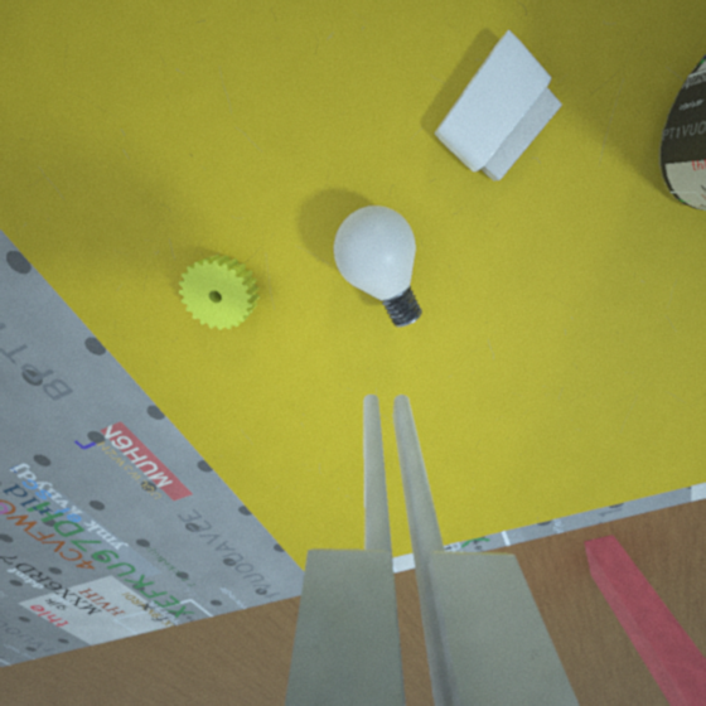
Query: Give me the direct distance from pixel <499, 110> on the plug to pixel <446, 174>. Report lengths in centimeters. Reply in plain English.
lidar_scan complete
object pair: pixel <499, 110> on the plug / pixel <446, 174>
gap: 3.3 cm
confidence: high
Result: 3.3 cm, as you mentioned.
